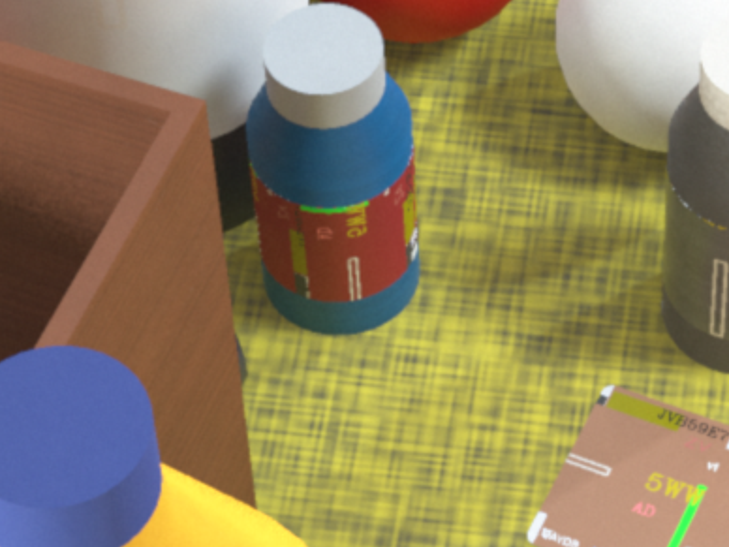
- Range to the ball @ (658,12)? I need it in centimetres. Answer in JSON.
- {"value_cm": 90.2}
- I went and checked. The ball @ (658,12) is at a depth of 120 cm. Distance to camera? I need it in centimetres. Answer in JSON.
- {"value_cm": 120}
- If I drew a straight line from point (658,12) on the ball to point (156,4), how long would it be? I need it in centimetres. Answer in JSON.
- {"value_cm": 17.9}
